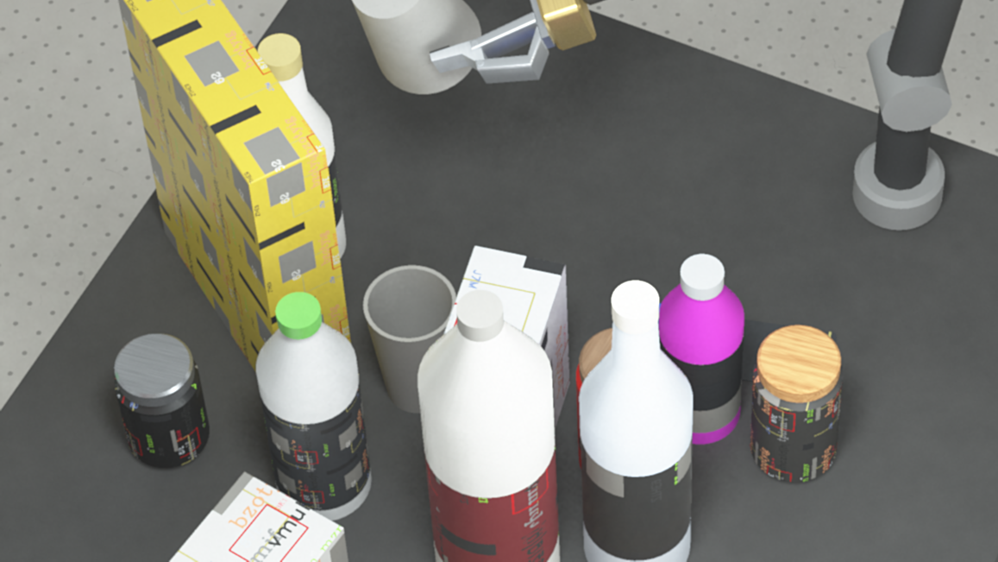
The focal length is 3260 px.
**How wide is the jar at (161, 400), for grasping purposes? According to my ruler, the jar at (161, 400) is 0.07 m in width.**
0.07 m

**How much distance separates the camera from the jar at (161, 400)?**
2.74 m

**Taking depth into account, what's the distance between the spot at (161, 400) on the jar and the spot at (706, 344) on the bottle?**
0.46 m

